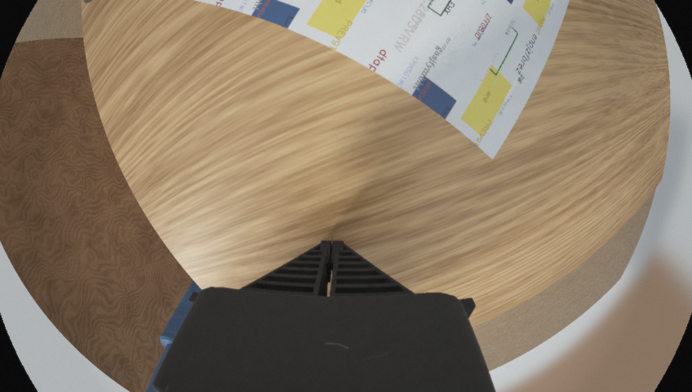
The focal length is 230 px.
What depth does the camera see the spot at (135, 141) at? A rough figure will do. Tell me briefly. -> 10 cm or so.
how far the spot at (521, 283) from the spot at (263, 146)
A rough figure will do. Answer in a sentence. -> That's roughly 24 cm.
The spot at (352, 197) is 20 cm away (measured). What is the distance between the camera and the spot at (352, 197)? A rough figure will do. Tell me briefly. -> Using the given value, 20 cm.
